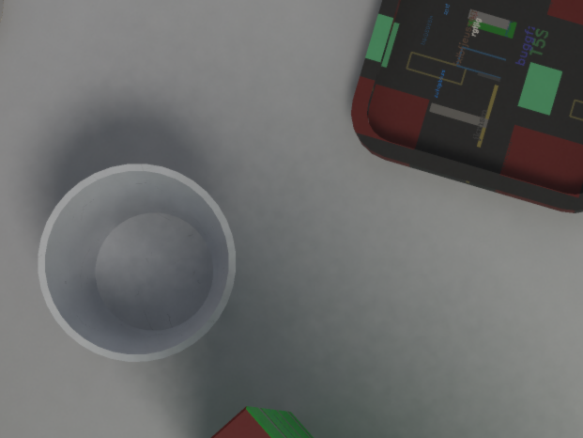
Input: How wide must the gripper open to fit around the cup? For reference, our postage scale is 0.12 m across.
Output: Close to 0.08 m.
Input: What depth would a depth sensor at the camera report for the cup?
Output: It's about 1.36 m away.
